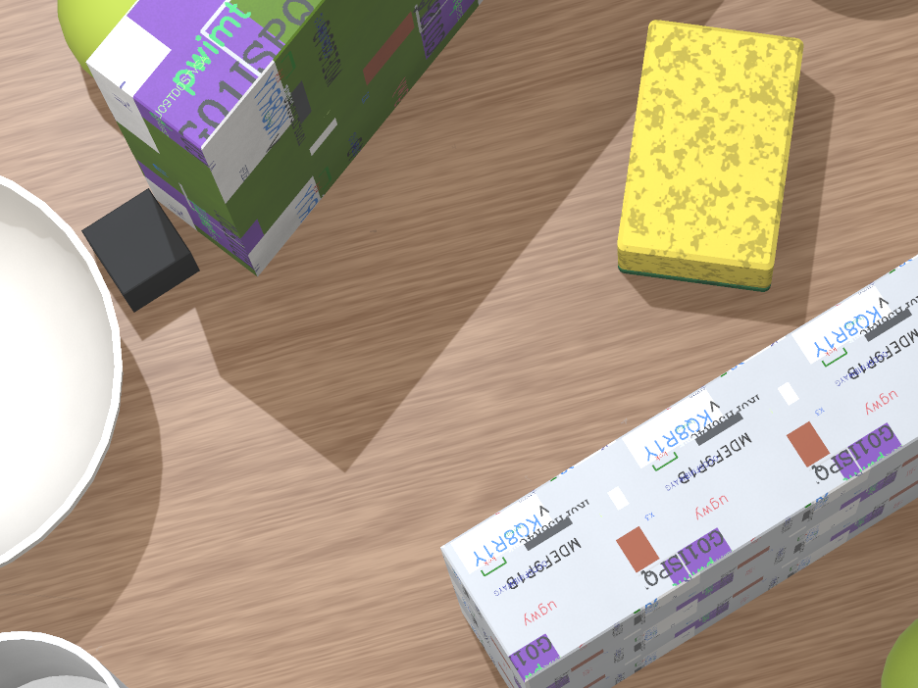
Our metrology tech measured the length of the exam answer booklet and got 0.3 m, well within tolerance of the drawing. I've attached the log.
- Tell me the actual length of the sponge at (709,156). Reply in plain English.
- The true length of the sponge at (709,156), not its pixel size, is 0.1 m.
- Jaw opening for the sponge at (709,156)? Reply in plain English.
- The physical width of the sponge at (709,156) comes out to 0.06 m.
